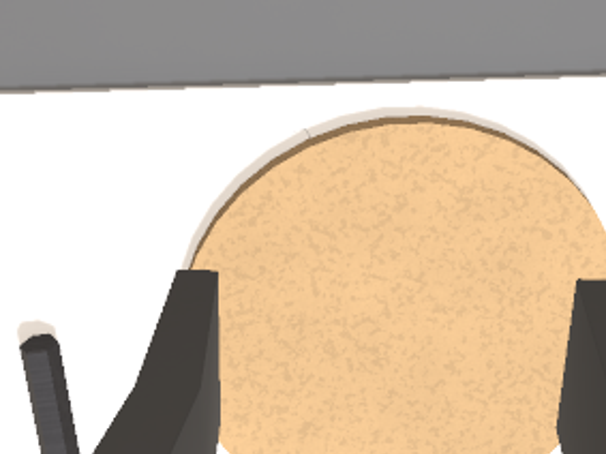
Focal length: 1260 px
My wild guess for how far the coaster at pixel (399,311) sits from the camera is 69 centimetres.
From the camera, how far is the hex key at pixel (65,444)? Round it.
roughly 26 centimetres
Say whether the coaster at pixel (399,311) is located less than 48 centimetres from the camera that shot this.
yes
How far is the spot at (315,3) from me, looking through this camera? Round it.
roughly 23 centimetres
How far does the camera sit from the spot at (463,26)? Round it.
roughly 23 centimetres
